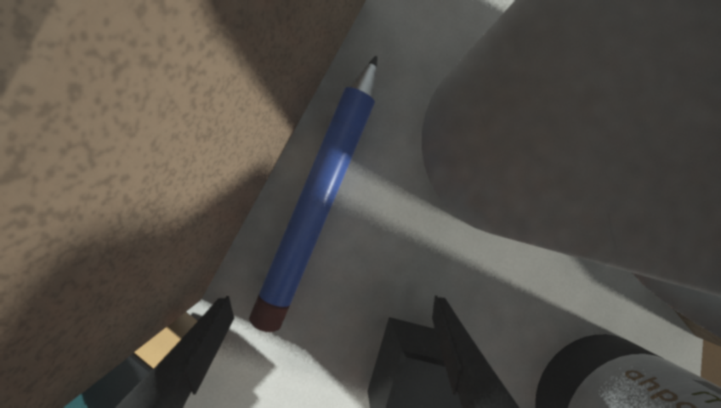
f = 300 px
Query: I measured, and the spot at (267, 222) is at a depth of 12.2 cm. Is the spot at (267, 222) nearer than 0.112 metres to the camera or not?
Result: Nope
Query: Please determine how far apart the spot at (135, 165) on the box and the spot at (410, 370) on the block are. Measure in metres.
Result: 0.095 metres
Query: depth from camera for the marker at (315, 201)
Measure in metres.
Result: 0.11 metres
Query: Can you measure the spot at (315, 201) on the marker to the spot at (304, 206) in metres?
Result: 0.004 metres
